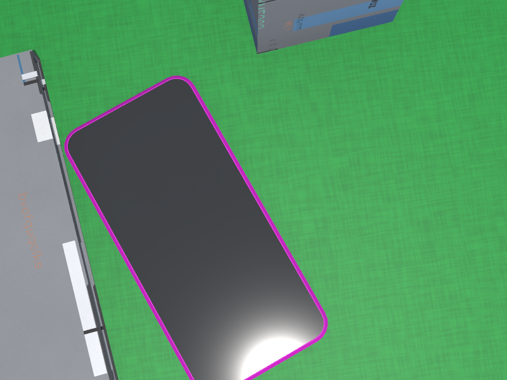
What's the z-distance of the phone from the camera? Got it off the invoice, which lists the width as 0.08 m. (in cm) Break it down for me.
Real span: about 8.0 cm (from the question)
Opposite edges: (131, 272), (260, 200)
Apparent span = sqrt((260 - 131)^2 + (272 - 200)^2) = 148 px
Focal length: about 810 px
Distance = focal length * real span / apparent span = 810 * 8.0 / 148 = 43.8 cm
